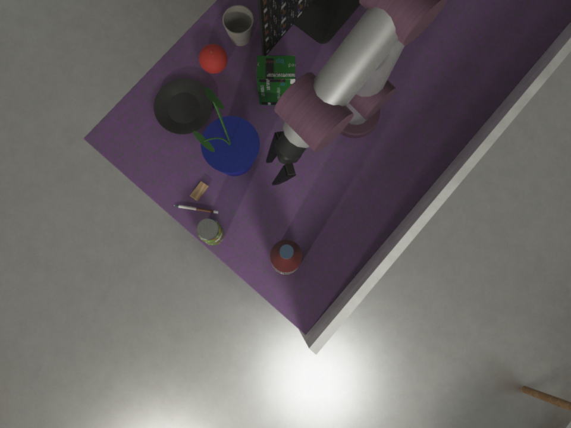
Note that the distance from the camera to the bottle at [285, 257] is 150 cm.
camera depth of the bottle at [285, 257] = 150 cm.
